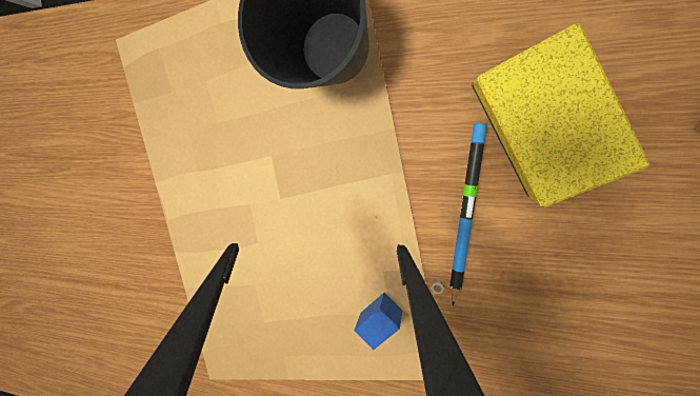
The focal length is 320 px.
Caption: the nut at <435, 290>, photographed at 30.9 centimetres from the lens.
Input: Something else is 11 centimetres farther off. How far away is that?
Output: 41.9 centimetres
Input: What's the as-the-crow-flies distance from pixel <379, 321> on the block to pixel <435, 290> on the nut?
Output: 6 centimetres
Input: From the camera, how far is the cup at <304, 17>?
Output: 26.4 centimetres
